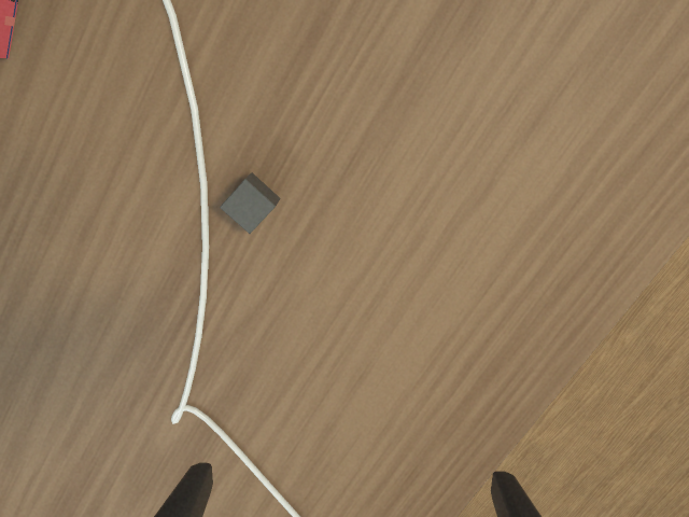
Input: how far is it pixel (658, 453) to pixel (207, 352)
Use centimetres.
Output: Roughly 139.9 cm in a straight line.
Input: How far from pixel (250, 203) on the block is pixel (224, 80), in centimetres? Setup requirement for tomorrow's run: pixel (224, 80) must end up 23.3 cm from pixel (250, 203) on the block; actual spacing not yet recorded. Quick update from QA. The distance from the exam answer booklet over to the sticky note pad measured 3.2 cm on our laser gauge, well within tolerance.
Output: Around 8.2 cm, point to point.
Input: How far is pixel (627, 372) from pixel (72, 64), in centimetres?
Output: Somewhere around 135.3 cm.
